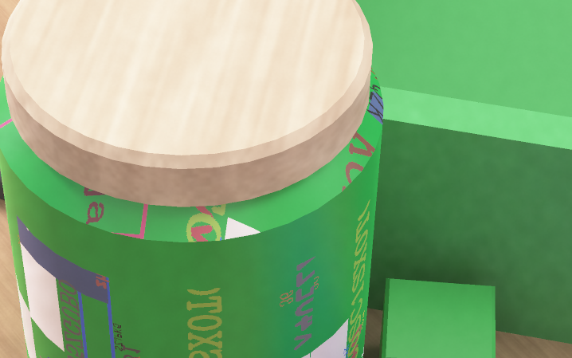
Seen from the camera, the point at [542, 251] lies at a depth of 44.9cm.
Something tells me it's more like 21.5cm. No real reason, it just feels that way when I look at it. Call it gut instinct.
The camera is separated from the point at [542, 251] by 44.9cm.
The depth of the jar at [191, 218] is 34.5cm.
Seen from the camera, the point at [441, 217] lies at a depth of 44.8cm.
